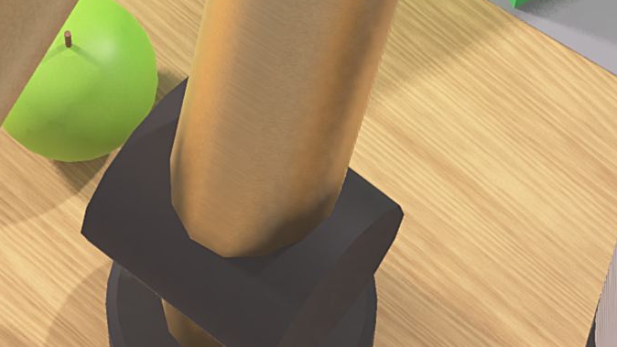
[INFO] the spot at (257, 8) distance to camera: 1064 millimetres.
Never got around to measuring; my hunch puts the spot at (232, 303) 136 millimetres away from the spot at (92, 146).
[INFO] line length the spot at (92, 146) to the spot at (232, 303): 145 millimetres.
